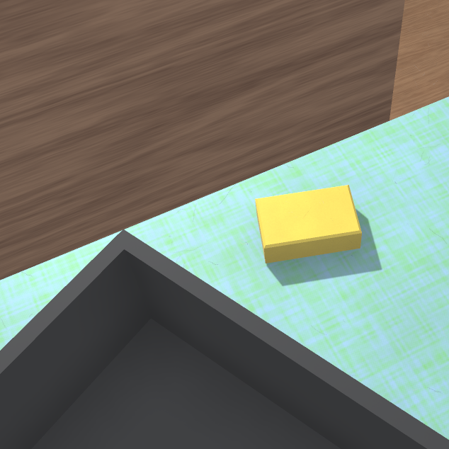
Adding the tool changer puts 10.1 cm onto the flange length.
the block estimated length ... 5.7 cm
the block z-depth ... 43.2 cm
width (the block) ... 3.9 cm
